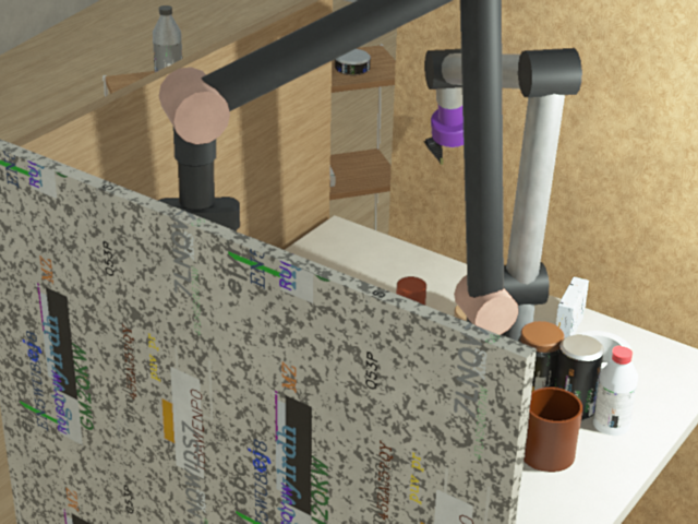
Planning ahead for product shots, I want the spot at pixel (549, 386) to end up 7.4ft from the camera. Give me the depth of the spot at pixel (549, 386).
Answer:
The camera is 7ft from the spot at pixel (549, 386).
